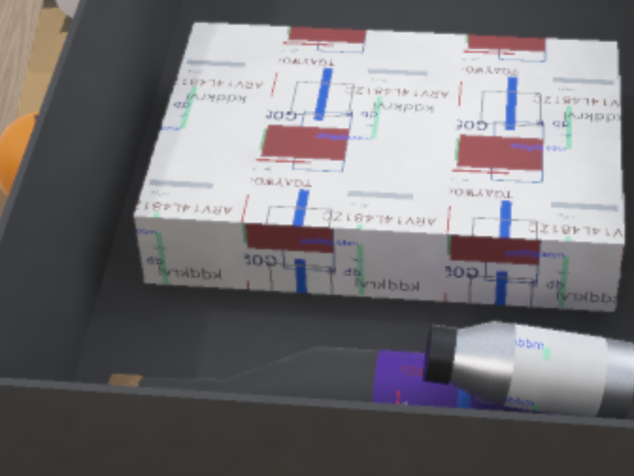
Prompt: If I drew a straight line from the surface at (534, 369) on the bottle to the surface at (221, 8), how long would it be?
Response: 19.8 inches

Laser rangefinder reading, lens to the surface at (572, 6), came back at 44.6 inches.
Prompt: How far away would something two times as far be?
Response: 89.2 inches

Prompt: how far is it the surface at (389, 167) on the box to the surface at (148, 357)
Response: 7.5 inches

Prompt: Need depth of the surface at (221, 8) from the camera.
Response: 45.3 inches

